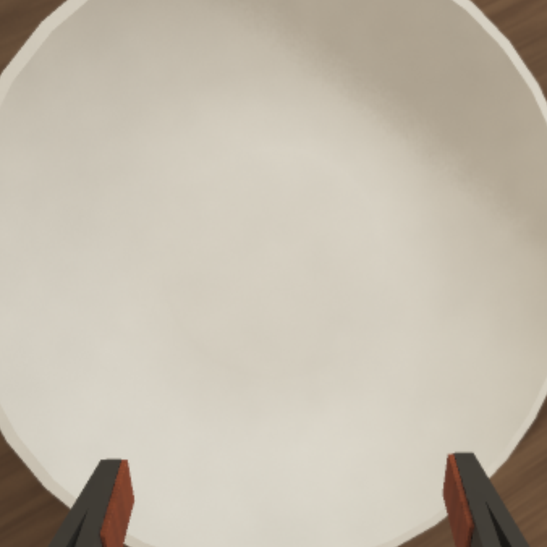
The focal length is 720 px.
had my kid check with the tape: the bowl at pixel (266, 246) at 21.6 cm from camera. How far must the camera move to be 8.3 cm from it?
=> 13.3 cm
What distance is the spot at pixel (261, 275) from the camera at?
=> ~21.6 cm
